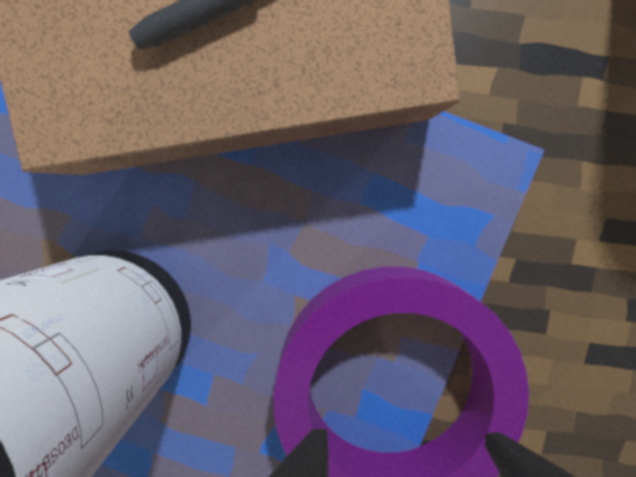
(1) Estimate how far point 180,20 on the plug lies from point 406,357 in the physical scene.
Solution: 0.161 m.
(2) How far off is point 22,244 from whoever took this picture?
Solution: 0.184 m.
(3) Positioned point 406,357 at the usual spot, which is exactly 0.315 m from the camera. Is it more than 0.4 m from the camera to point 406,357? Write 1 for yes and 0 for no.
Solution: 0
